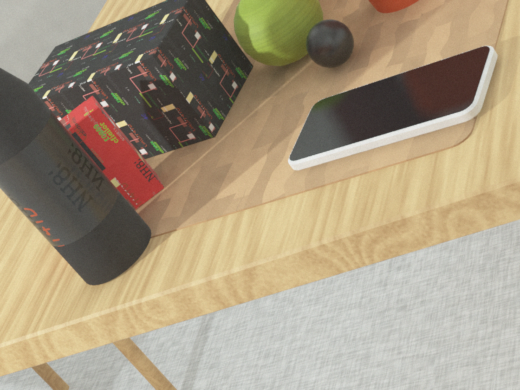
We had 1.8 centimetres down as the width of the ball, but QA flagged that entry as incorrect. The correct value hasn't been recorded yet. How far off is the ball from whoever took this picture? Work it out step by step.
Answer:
Real size: about 3.4 cm
Edge pixels: (312, 60), (347, 26)
Apparent size = sqrt((347 - 312)^2 + (60 - 26)^2) = 49 px
Focal length: about 1240 px
Distance = focal length * real size / apparent size = 1240 * 3.4 / 49 = 86.0 cm
